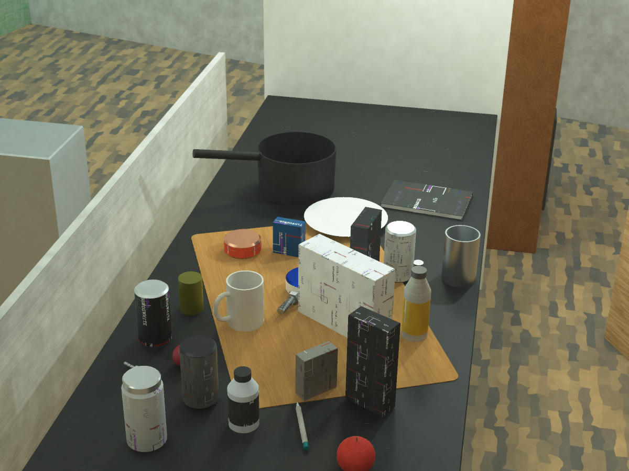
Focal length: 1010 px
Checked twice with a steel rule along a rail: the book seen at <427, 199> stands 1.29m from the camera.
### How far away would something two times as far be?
2.58m

